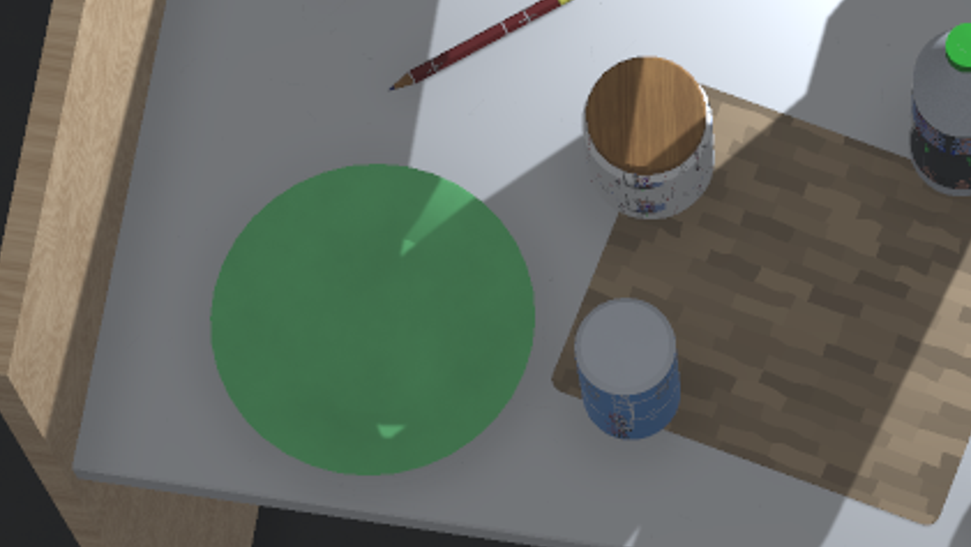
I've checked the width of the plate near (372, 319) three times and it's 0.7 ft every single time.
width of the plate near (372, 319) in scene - 0.7 ft
